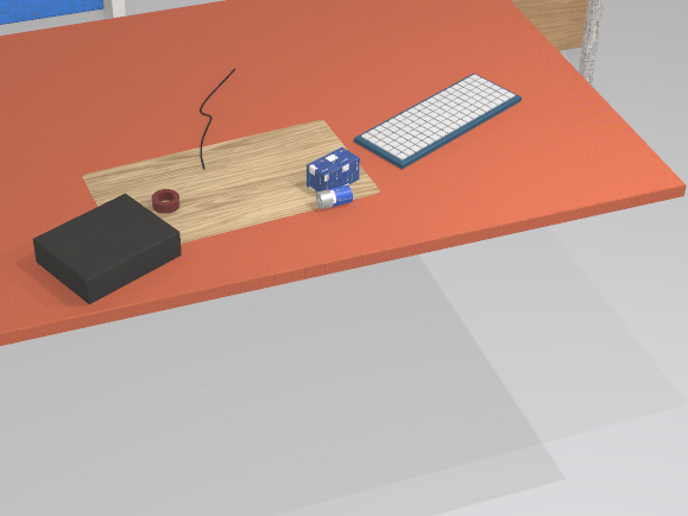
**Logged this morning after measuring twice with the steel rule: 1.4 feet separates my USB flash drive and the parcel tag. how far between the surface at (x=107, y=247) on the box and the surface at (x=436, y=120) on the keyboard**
around 2.5 feet

